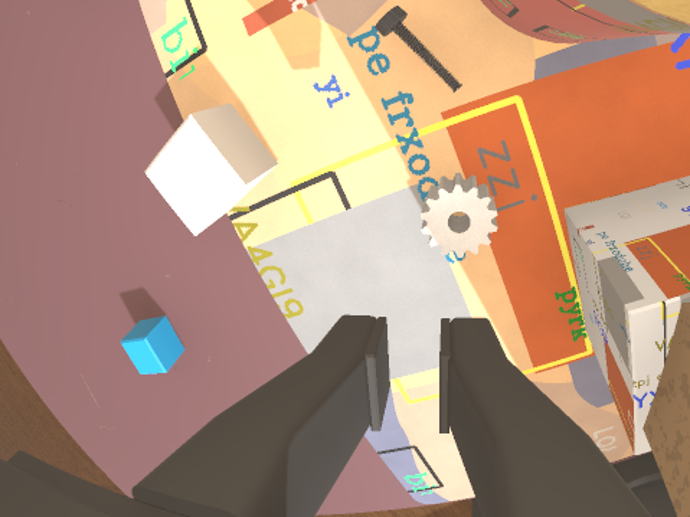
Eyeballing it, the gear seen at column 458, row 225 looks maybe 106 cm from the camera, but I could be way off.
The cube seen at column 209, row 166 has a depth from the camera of 15 cm.
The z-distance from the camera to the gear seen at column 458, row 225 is 16 cm.
